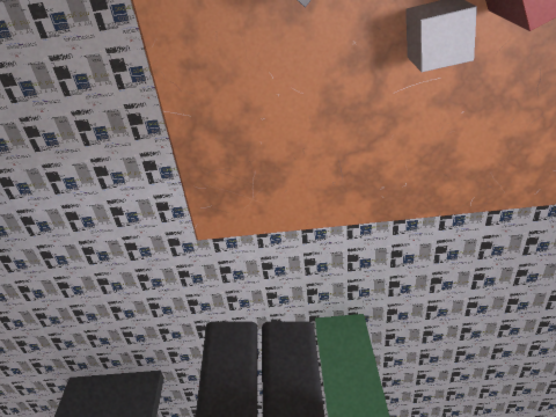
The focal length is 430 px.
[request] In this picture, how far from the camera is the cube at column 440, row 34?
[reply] 10.8 in
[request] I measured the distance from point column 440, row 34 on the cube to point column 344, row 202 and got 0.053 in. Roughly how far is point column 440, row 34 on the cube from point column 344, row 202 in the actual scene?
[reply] That 0.053 in doesn't fit this picture. I'd estimate 6.2 in.
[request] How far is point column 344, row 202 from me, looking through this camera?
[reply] 15.2 in
